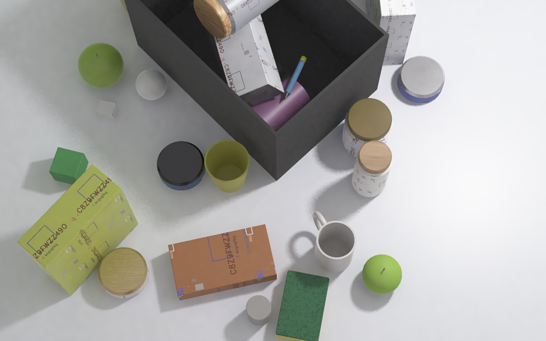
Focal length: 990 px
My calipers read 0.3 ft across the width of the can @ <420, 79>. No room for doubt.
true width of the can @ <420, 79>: 0.3 ft
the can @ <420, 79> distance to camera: 6.5 ft
